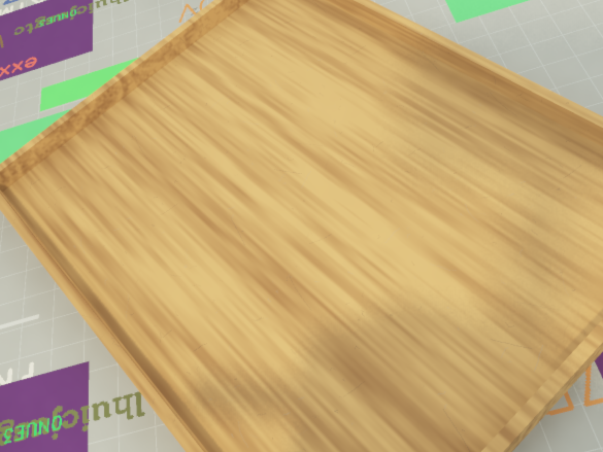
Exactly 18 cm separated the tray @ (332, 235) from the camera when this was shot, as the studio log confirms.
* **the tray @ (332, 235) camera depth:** 18 cm
